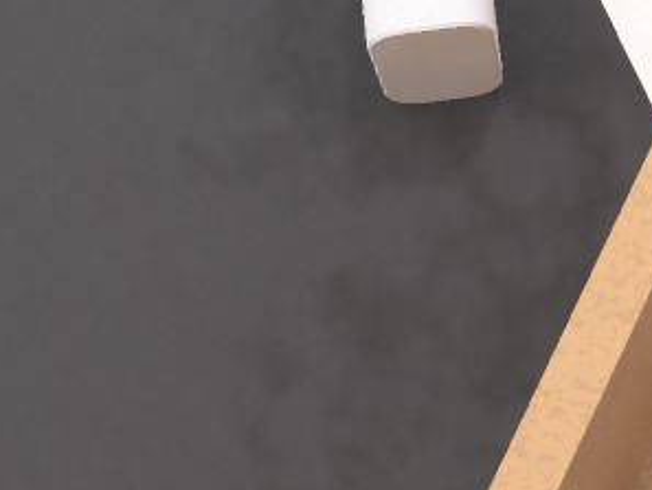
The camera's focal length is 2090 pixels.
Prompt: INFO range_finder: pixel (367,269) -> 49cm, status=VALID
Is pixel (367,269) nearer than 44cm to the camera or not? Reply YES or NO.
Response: NO

